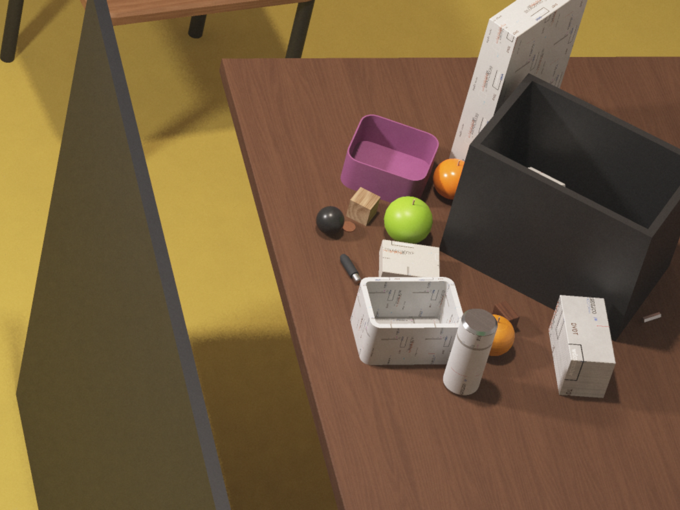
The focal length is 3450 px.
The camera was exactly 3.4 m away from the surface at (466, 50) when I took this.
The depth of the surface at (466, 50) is 3.4 m.
